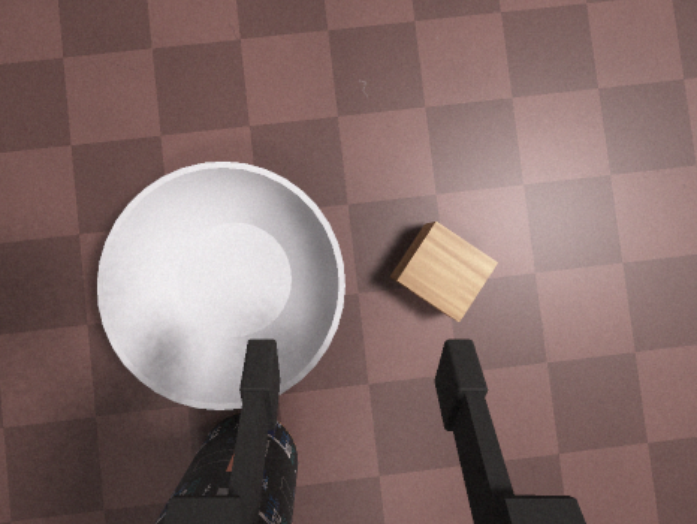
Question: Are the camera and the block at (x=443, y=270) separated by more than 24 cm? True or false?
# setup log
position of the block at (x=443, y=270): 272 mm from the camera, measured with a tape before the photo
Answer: True.

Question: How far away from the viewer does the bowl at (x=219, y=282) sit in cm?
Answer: Roughly 28.8 cm.

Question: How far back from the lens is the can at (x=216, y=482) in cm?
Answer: Roughly 20.6 cm.

